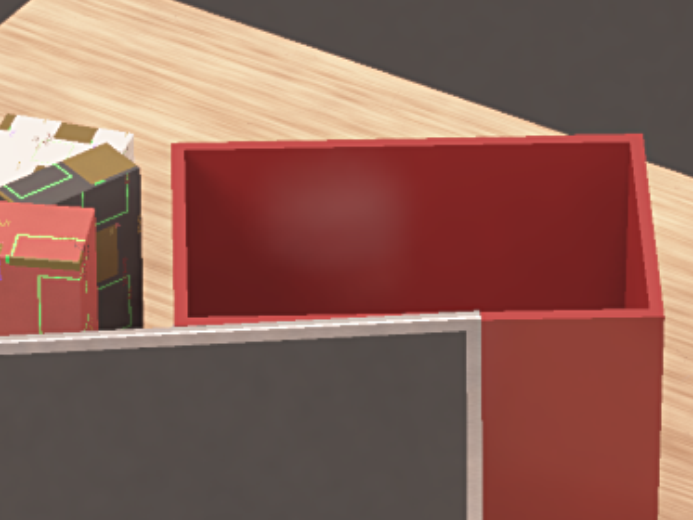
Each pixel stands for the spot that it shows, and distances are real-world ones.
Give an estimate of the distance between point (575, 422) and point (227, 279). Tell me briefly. About 0.29m, straight-line.
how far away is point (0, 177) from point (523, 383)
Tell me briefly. roughly 0.46m
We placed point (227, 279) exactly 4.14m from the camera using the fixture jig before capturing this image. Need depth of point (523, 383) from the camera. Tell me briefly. 3.96m.
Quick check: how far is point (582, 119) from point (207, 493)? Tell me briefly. Straight line: 1.69m.
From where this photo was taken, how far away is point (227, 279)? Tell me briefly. The answer is 4.14m.
